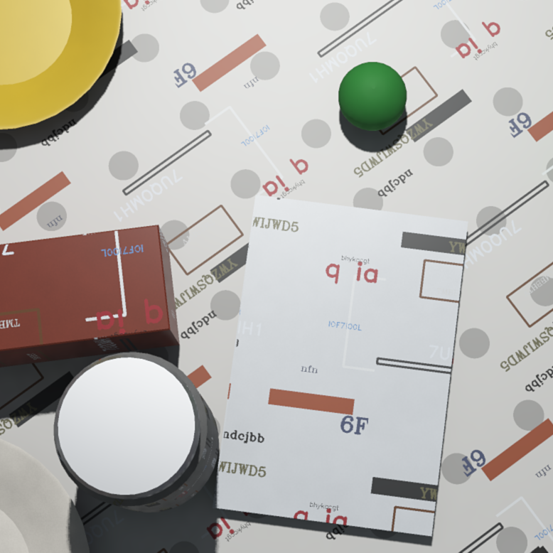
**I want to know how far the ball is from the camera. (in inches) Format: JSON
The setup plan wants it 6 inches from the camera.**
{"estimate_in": 42}

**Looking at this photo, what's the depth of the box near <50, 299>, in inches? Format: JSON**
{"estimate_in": 40}

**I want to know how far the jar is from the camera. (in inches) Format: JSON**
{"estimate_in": 36}

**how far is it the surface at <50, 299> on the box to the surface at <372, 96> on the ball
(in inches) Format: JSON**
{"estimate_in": 9}

